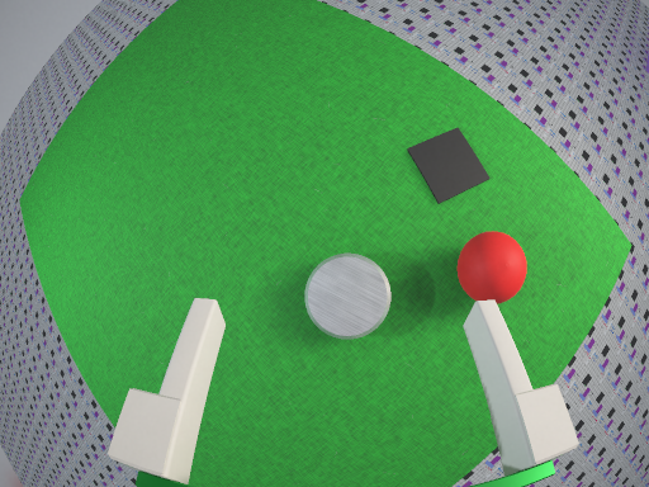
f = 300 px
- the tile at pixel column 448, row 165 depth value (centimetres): 31.6
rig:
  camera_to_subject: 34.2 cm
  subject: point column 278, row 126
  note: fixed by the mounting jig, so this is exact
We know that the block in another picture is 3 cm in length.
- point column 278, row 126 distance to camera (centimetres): 34.2
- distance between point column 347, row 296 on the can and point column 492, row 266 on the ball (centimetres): 13
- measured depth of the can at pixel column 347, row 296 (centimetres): 26.6
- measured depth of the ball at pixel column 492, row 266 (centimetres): 21.9
